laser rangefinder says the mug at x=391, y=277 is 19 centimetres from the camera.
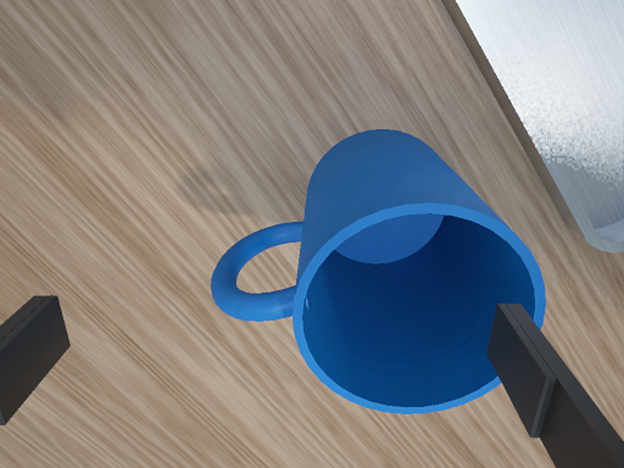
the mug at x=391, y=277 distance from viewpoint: 19 centimetres
